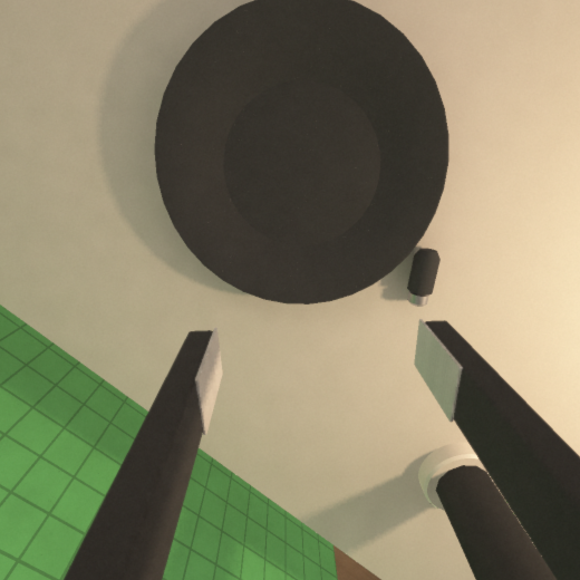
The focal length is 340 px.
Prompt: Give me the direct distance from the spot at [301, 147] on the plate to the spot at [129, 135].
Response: 142 millimetres.

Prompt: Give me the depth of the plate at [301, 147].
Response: 283 millimetres.

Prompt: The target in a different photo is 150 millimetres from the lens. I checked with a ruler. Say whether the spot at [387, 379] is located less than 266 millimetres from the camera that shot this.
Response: No.

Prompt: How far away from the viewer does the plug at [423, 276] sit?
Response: 306 millimetres.

